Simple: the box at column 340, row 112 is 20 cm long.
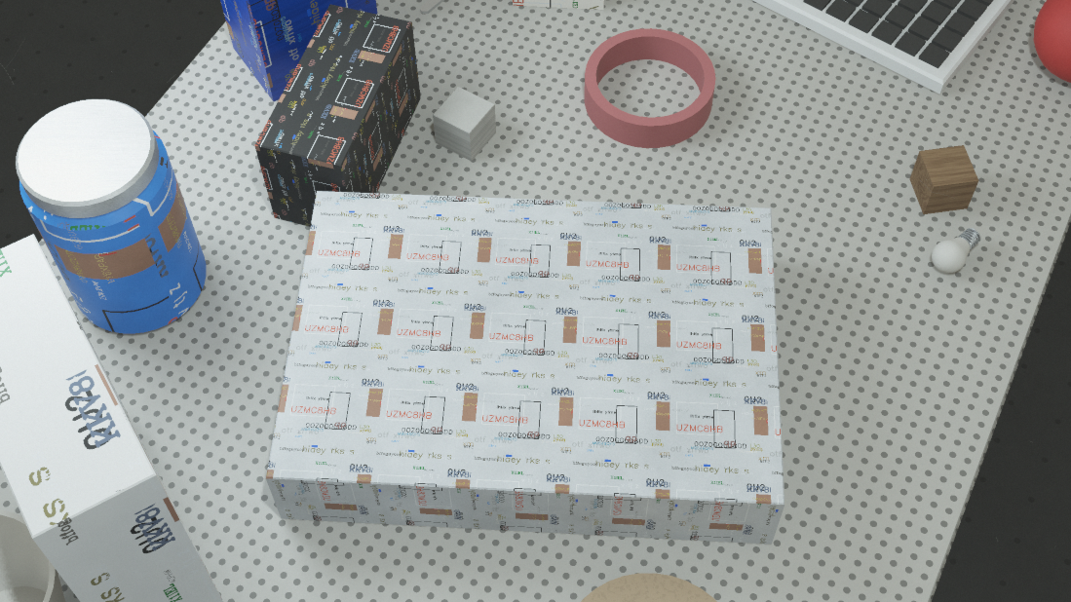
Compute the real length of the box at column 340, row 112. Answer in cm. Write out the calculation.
Actual span = 20.0 cm (from the question)
There's nothing to calculate: the length is 20.0 cm.
